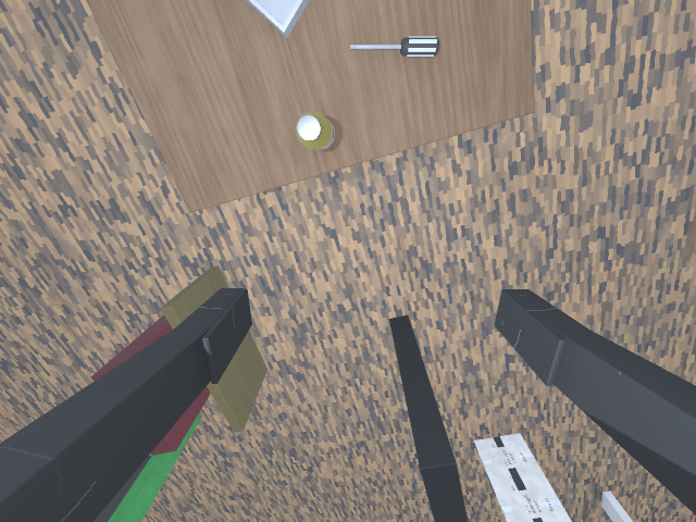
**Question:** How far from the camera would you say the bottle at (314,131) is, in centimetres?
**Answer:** 37 centimeters.

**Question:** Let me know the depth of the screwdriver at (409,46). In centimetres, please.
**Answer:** Approximately 43 centimeters.

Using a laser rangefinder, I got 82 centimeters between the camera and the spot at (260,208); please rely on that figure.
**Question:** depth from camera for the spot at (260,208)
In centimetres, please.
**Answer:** Using the given value, 82 centimeters.

